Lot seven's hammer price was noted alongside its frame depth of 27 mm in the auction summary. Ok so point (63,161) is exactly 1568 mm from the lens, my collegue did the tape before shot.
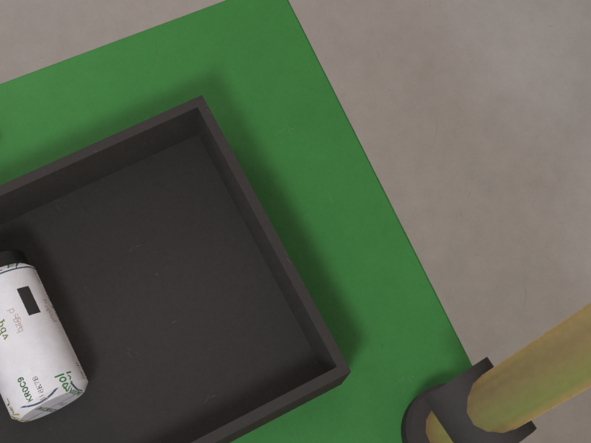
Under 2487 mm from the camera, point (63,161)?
Yes

